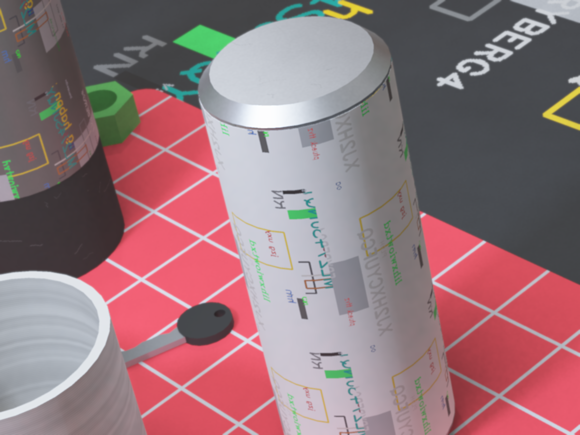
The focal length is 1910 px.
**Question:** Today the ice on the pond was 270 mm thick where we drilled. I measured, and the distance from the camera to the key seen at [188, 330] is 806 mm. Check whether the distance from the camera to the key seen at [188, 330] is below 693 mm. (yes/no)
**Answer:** No

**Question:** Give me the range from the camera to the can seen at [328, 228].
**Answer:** 645 mm

